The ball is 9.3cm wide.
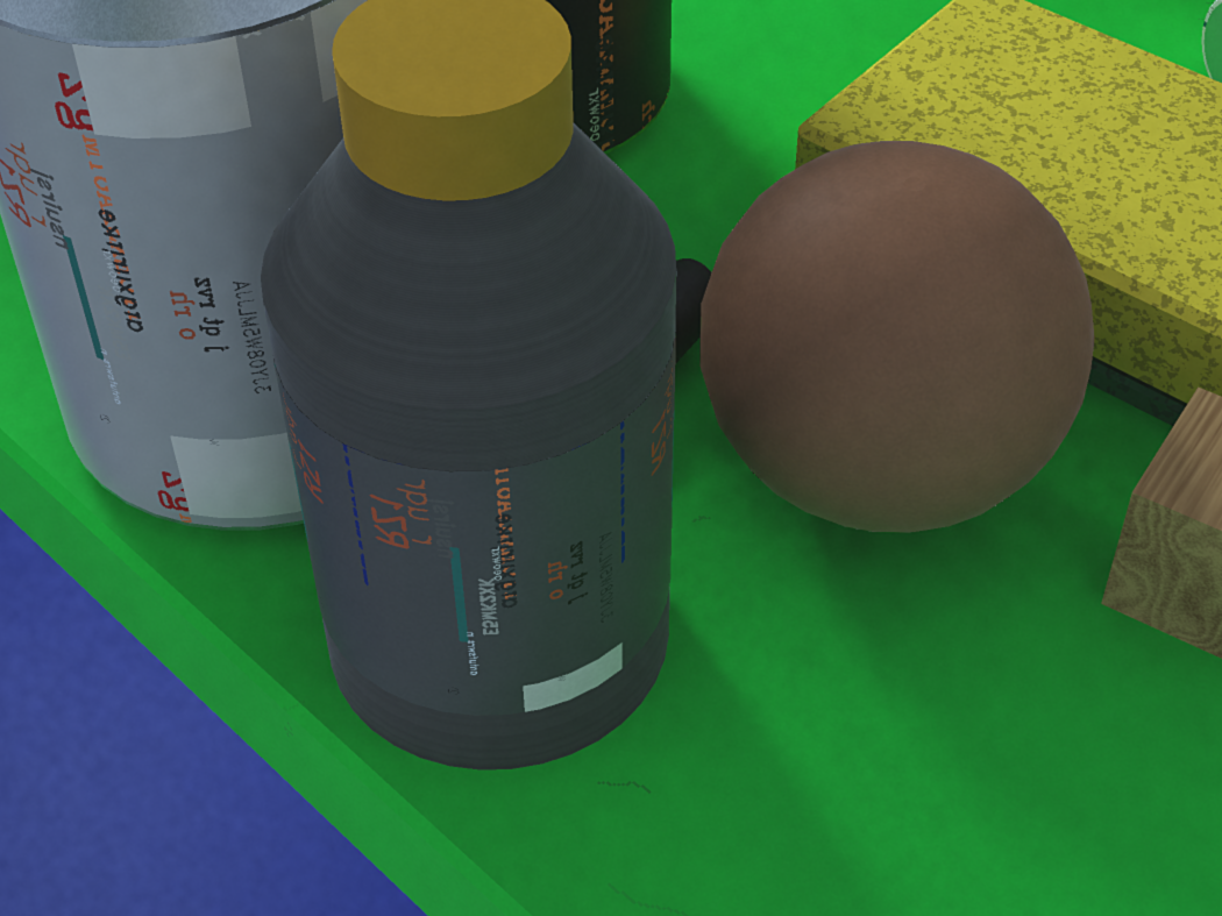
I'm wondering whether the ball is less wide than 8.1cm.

No

